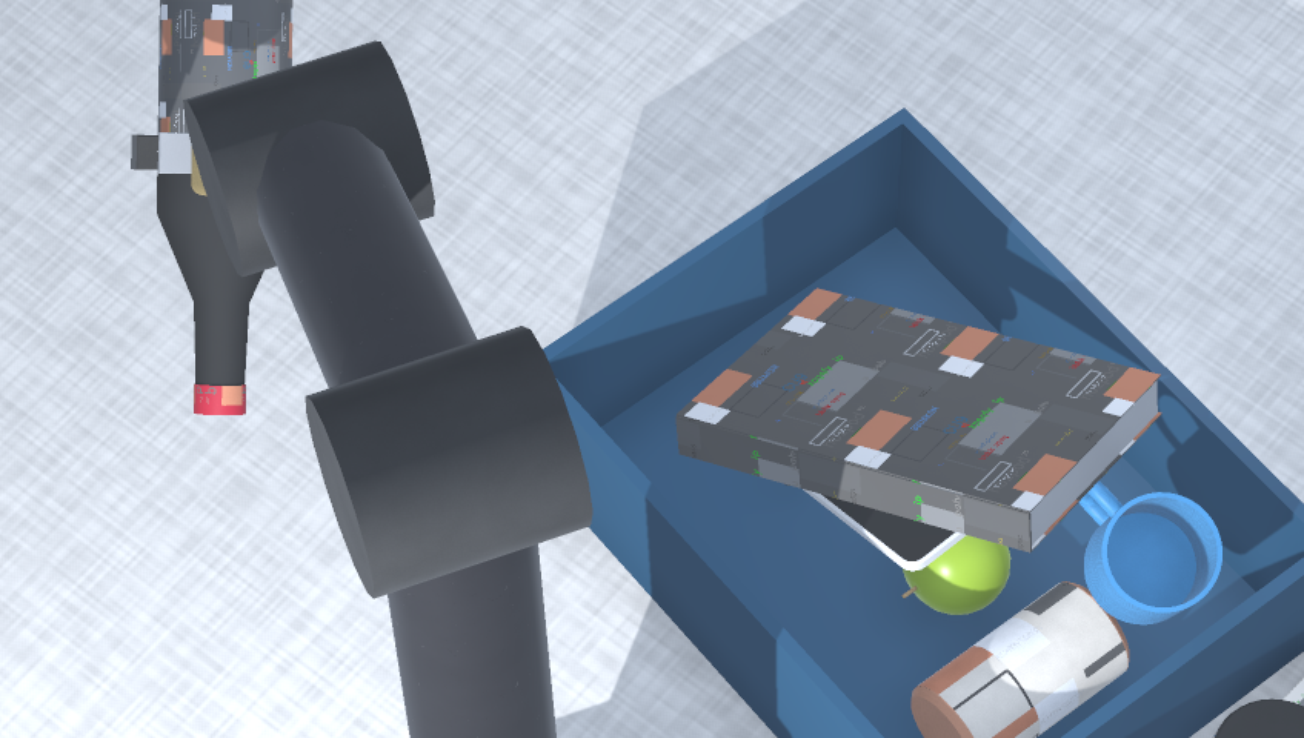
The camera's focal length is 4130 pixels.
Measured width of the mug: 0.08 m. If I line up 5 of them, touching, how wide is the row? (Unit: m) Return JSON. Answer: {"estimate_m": 0.4}
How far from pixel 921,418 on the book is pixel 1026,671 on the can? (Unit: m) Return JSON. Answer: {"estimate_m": 0.17}
